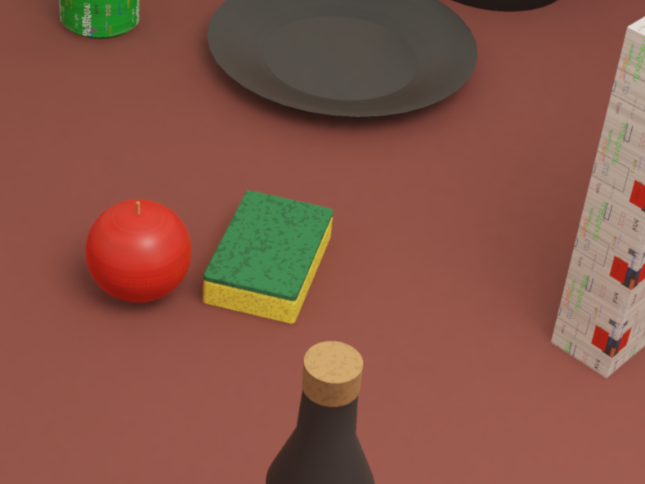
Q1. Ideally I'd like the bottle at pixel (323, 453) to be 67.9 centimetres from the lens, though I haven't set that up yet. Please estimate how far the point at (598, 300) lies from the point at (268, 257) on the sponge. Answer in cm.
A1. 25.1 centimetres.

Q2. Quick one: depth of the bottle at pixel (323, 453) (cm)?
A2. 73.3 centimetres.

